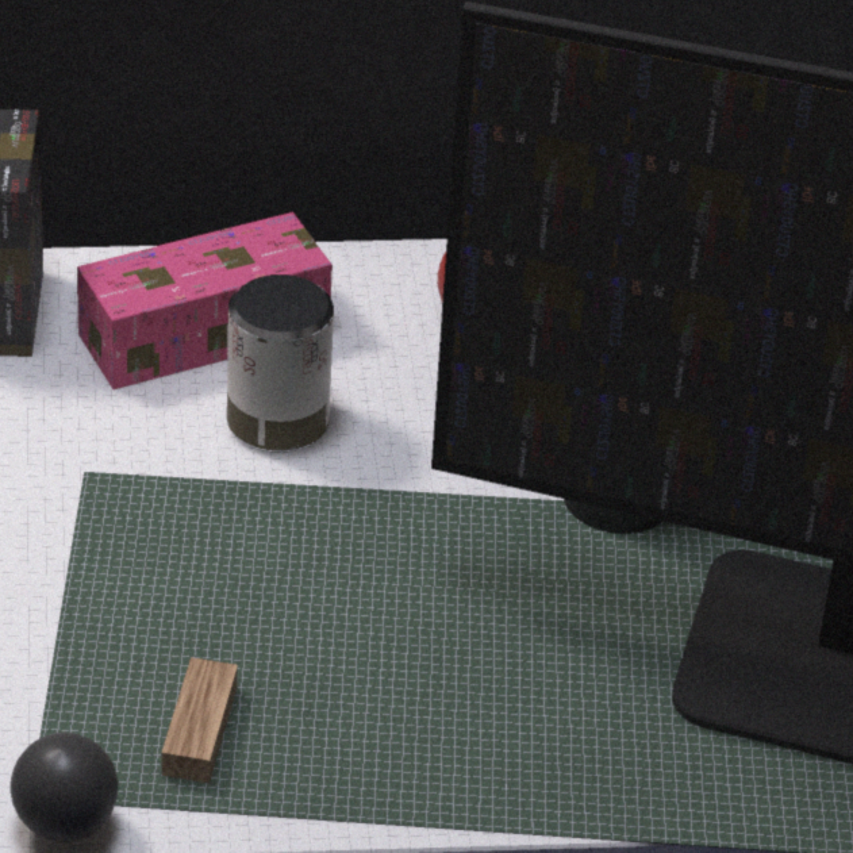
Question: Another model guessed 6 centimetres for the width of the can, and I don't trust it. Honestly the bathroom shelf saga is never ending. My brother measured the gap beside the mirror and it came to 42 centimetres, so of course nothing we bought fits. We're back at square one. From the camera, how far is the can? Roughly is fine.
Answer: 218 centimetres

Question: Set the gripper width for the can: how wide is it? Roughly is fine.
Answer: 7 centimetres

